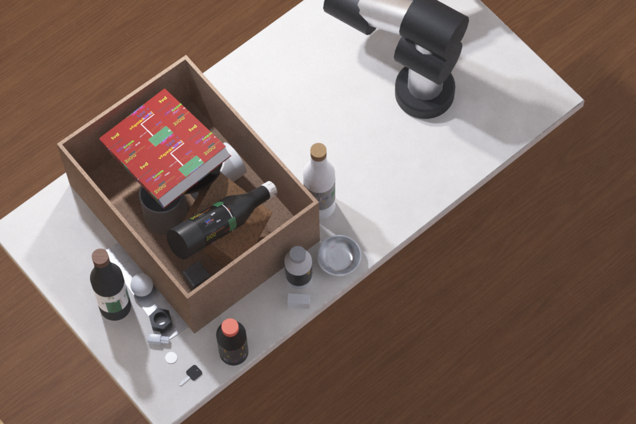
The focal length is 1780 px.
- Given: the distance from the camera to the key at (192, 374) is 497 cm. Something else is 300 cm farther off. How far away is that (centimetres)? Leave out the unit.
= 797
